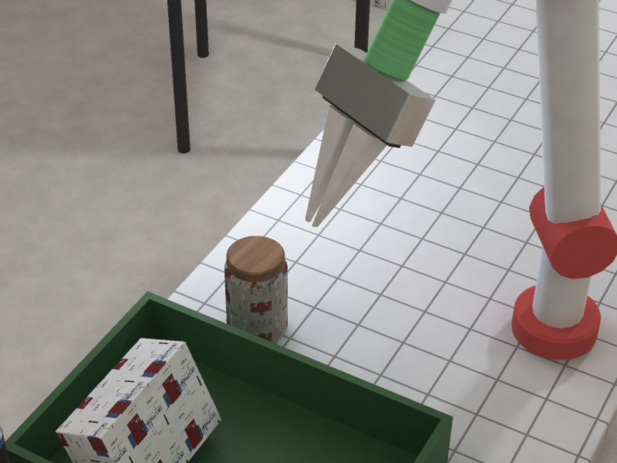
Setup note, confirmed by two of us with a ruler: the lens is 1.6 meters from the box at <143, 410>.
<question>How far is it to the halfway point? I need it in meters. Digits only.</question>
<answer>0.8</answer>
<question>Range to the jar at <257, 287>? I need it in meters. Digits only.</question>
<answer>1.79</answer>
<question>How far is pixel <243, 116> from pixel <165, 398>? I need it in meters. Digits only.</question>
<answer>2.09</answer>
